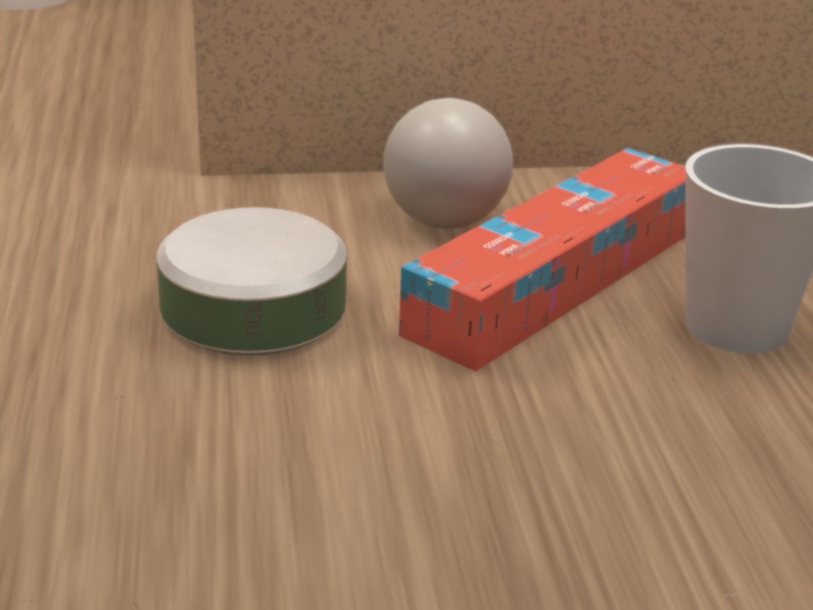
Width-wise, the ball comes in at 65 millimeters.
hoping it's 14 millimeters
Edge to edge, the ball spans 65 millimeters.
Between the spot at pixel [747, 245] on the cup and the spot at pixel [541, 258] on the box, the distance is 89 millimeters.
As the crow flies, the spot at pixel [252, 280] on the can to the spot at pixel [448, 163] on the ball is 135 millimeters.
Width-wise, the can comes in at 83 millimeters.
